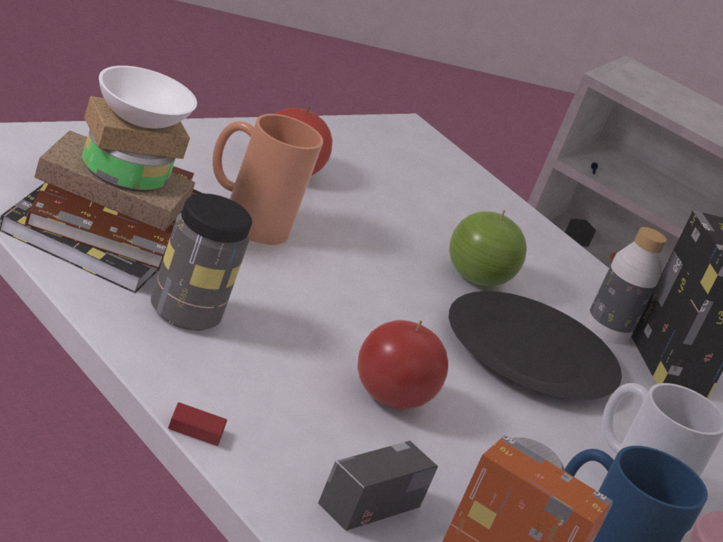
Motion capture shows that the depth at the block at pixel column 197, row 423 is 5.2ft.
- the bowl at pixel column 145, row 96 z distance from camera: 6.1ft
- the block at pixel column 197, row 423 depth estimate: 5.2ft
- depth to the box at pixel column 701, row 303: 6.4ft
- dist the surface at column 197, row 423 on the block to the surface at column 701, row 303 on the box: 2.2ft
